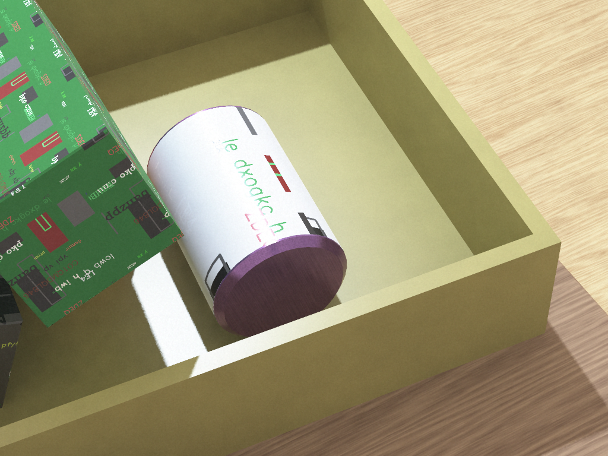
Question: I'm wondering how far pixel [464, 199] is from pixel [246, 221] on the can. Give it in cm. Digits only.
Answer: 13

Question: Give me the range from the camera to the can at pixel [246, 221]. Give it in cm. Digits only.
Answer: 69

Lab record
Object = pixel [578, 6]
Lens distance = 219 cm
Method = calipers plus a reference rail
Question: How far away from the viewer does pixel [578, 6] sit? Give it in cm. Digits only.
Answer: 219

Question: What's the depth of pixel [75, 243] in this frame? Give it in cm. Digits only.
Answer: 66

